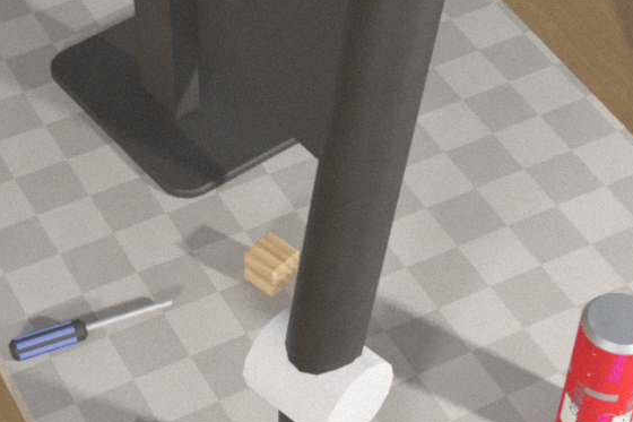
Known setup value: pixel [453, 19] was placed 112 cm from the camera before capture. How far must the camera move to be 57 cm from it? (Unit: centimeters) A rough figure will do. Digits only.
55

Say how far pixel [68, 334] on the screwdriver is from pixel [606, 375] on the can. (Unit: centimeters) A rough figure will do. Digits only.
30

